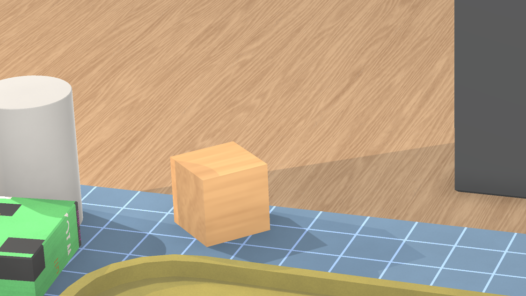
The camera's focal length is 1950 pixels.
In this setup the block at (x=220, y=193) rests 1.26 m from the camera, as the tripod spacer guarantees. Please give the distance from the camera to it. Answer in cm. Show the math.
Depth ≈ 126.0 cm (given)
There's nothing to calculate: the depth is 126.0 cm.
